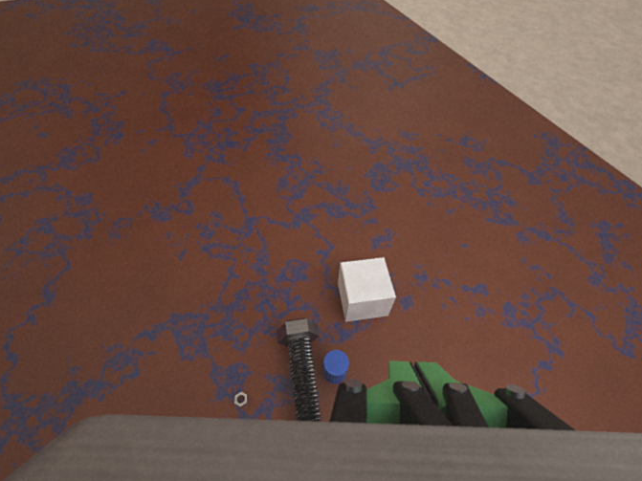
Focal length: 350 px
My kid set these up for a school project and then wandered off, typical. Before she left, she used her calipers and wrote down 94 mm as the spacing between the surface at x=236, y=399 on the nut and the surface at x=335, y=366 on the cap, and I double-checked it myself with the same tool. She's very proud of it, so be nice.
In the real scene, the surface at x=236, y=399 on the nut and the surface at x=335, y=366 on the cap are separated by 94 mm, point to point.
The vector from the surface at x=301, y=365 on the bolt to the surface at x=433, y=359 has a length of 133 mm.
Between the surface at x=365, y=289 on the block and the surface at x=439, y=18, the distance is 2984 mm.
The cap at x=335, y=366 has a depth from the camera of 310 mm.
